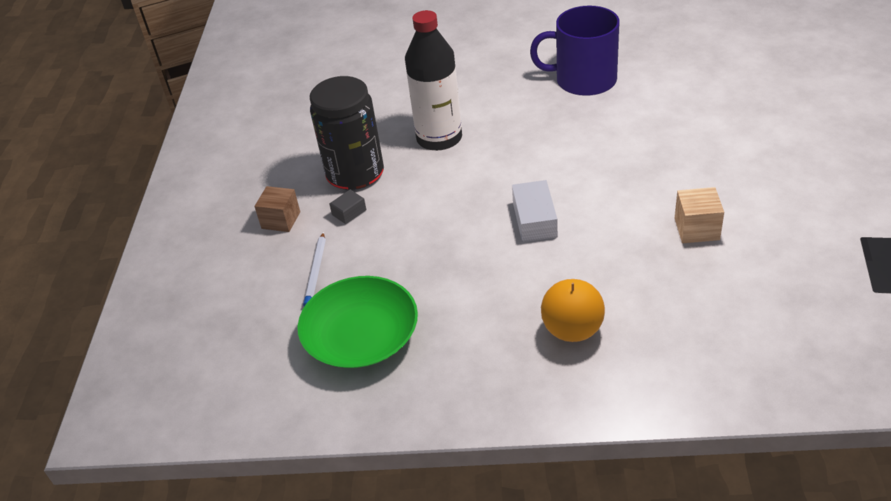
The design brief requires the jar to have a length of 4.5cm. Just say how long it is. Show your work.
Depth: about 117.2 cm
Edge pixels: (335, 77), (357, 189)
Size in pixels = sqrt((357 - 335)^2 + (189 - 77)^2) = 114 px
Focal length: about 930 px
Actual size = depth * size in pixels / focal length = 117.2 * 114 / 930 = 14.4 cm
